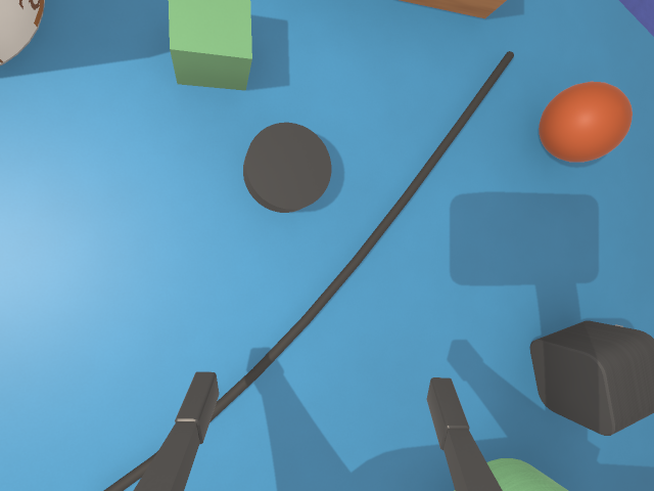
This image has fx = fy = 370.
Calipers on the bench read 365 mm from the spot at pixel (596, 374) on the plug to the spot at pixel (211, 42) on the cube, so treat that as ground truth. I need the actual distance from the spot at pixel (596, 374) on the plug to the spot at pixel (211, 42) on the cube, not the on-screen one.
365 mm
